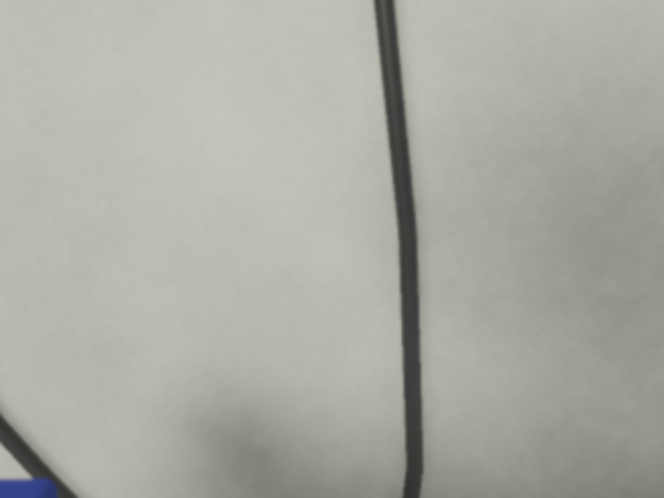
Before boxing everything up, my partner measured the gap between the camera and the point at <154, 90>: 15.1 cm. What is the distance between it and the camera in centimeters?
15.1 cm

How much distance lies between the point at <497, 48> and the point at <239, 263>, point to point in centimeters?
6.1 cm

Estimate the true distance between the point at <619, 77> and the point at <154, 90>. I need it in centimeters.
8.3 cm

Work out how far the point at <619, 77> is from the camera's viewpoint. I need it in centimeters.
15 cm

